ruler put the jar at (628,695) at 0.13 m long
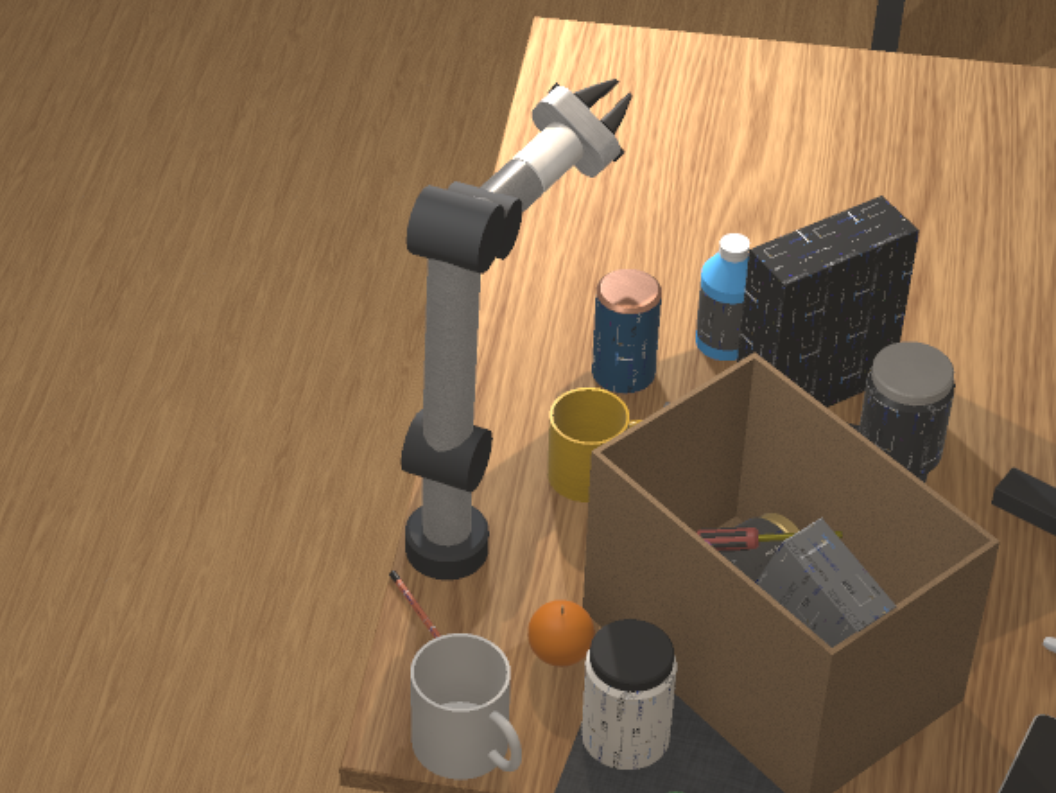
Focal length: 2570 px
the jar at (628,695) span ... 0.13 m.
